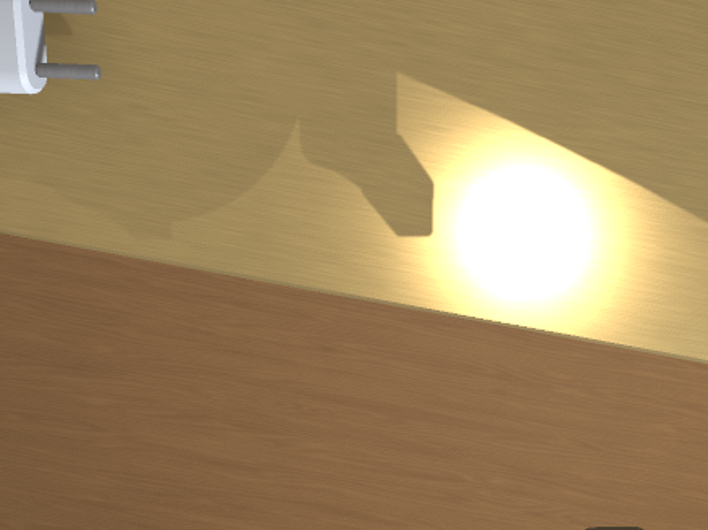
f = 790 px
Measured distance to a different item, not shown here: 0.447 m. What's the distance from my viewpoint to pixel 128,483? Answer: ~1.161 m
